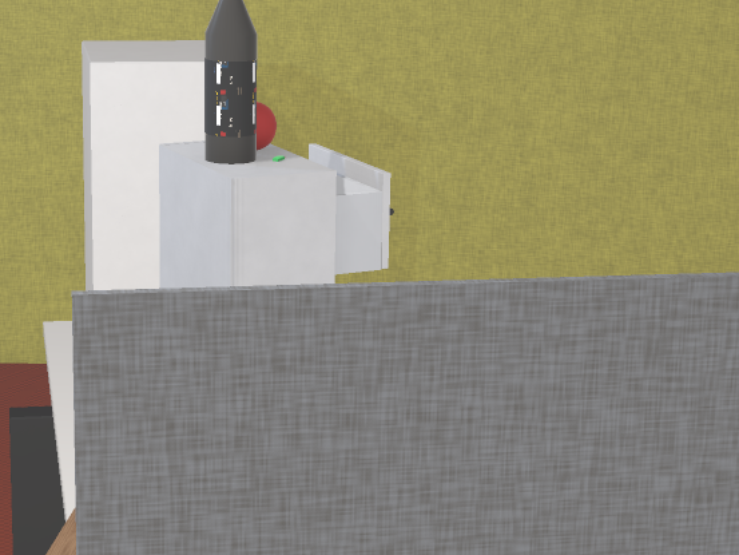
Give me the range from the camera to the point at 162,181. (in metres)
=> 2.97 m
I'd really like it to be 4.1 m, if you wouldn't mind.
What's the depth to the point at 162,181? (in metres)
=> 2.97 m
